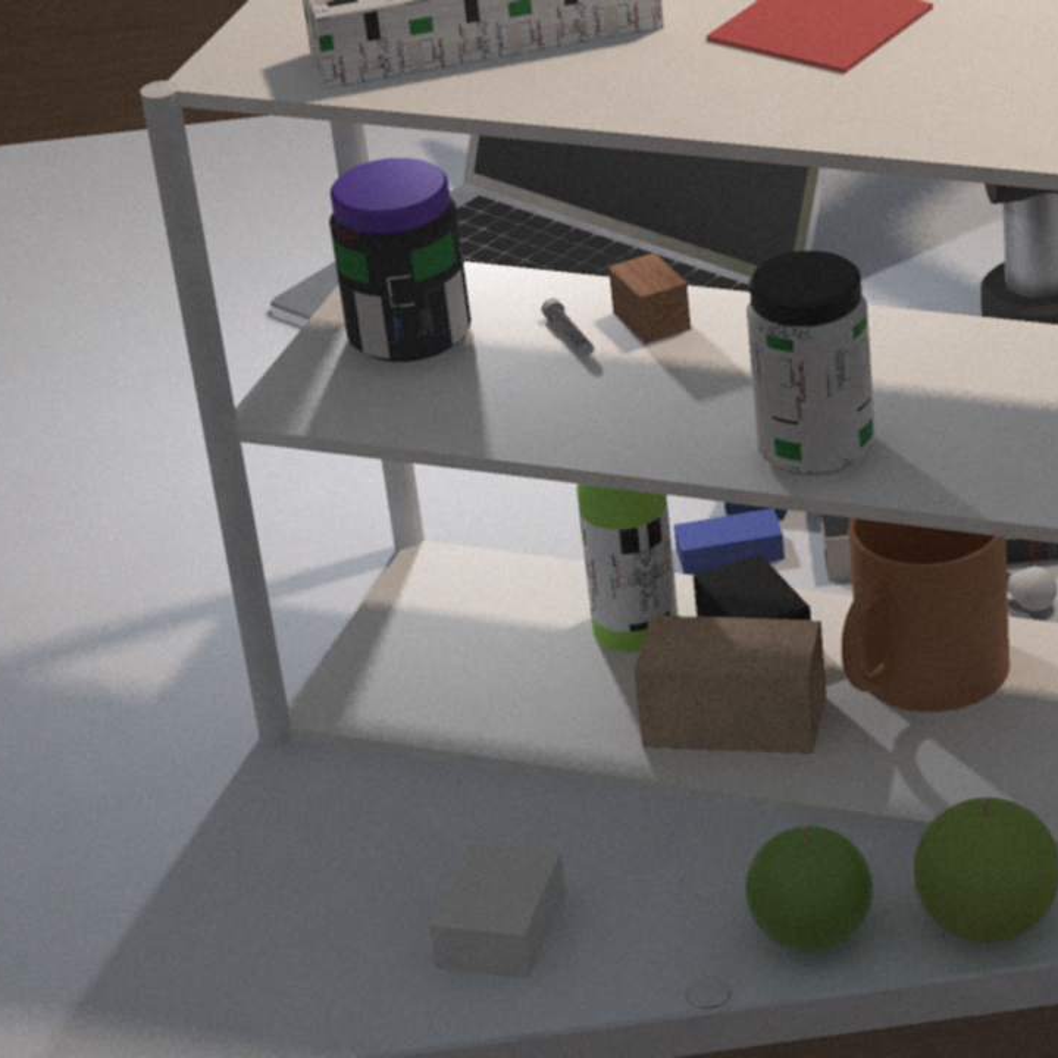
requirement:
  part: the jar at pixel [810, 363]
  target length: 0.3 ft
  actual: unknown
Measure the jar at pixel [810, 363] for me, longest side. 0.4 ft.
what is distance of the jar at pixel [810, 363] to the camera 6 ft.
